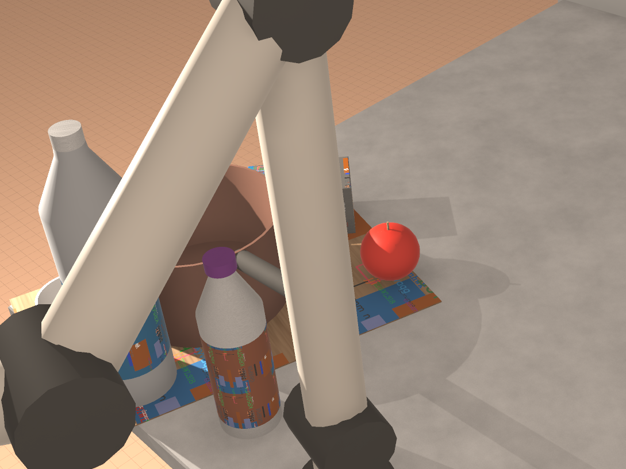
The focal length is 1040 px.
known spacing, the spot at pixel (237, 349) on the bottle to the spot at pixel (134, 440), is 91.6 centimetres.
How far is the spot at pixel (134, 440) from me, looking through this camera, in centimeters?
approximately 157.8 centimetres
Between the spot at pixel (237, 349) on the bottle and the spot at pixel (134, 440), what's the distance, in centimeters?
91.6 centimetres
